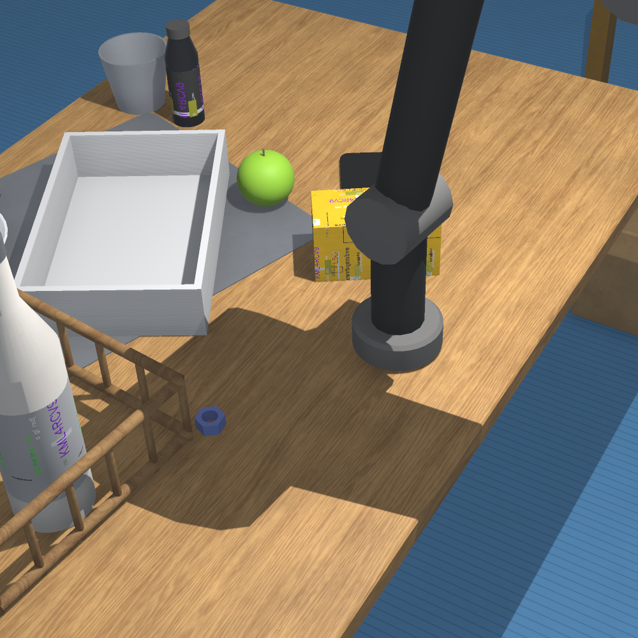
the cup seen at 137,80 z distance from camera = 60.6 in
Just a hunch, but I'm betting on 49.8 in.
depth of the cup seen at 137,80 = 60.6 in
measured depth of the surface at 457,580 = 72.4 in
